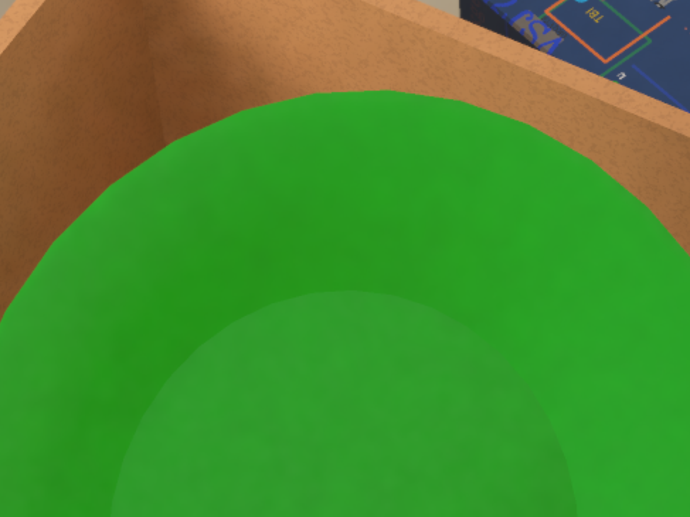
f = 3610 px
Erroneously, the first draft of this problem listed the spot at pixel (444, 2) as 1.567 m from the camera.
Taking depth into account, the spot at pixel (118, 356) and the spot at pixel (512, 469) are 0.096 m apart.
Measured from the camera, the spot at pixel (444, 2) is 1.341 m away.
